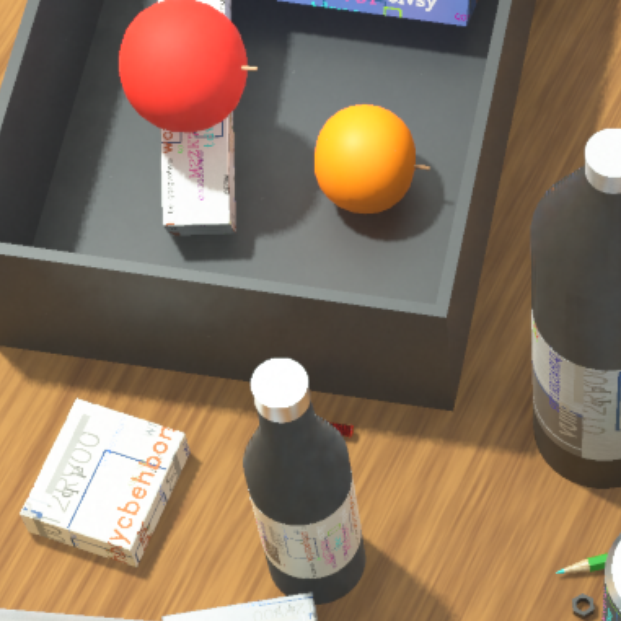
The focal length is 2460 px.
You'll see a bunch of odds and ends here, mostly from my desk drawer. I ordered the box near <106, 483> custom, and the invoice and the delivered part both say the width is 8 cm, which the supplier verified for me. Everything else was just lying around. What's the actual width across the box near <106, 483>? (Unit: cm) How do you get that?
Real size = 8.0 cm, as given
So the width is 8.0 cm.
